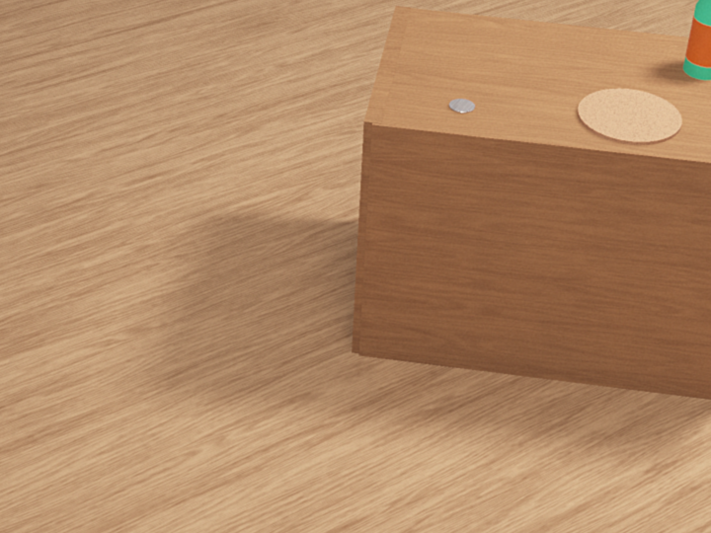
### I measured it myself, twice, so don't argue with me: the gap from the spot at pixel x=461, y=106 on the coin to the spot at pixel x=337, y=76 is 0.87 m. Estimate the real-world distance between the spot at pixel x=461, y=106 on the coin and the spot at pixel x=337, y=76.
0.87 m, going by the figure you gave.

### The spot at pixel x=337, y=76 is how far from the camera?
It's 2.77 m away.

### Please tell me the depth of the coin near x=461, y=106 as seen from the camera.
1.93 m from the camera.

